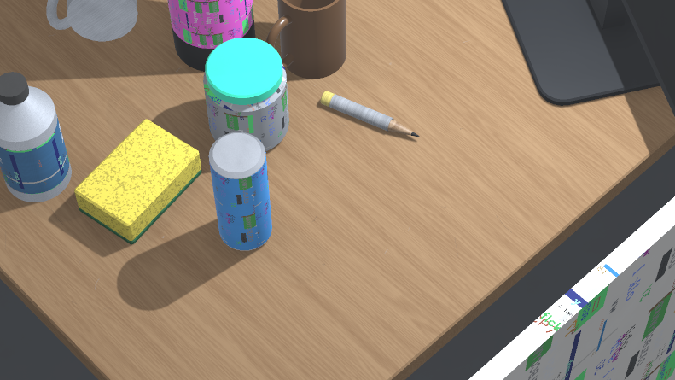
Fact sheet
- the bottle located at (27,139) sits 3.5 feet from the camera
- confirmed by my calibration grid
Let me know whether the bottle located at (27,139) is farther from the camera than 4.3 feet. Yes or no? no
